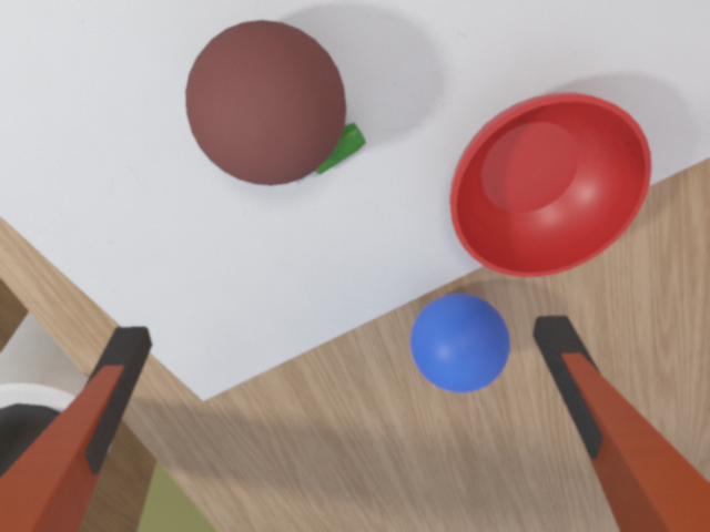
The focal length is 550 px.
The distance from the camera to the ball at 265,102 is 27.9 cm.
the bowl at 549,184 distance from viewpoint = 40.9 cm
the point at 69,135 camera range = 37.3 cm
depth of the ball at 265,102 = 27.9 cm
